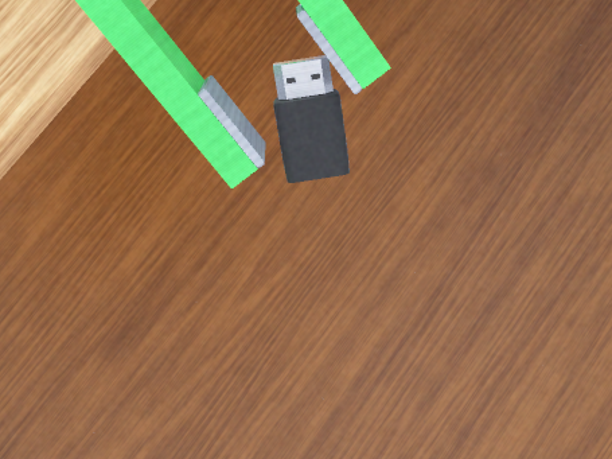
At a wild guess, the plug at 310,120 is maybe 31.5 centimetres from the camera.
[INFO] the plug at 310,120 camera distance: 21.6 centimetres.
